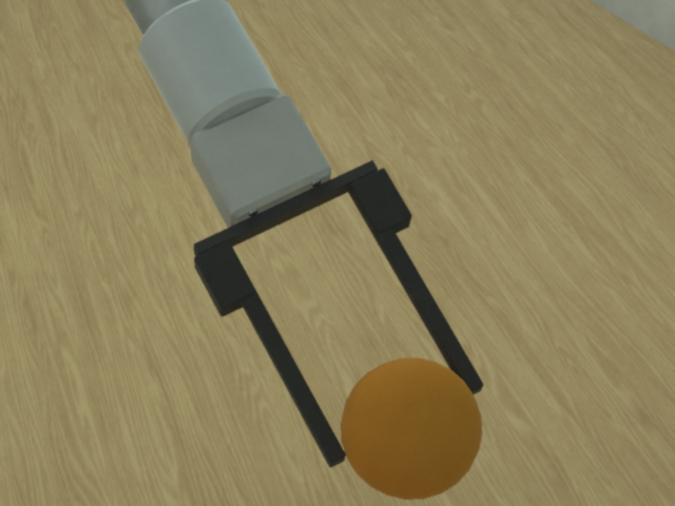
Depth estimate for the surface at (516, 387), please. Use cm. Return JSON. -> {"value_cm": 261.8}
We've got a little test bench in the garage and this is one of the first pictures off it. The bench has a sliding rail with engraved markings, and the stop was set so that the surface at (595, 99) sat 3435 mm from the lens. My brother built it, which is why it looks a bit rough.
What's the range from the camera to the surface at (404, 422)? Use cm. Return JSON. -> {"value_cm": 69.9}
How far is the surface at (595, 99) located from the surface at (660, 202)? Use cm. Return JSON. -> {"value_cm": 44.7}
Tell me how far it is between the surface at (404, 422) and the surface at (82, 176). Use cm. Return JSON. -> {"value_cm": 241}
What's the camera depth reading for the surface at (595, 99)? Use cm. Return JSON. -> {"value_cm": 343.5}
